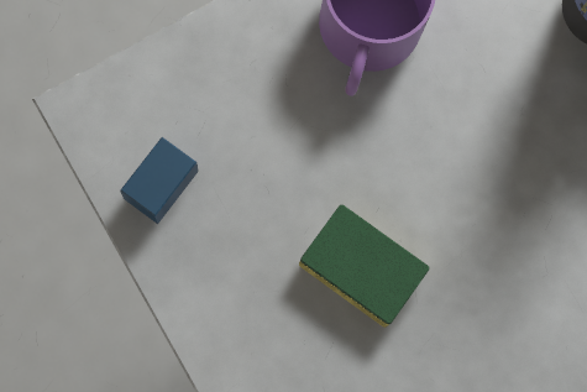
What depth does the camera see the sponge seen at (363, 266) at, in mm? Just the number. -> 1042
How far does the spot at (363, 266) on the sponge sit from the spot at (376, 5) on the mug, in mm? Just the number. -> 239
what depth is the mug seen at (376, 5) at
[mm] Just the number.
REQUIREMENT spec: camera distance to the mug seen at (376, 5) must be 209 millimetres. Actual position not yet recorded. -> 1117
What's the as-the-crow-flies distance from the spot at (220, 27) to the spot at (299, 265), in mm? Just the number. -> 223
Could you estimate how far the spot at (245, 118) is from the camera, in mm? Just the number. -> 1096
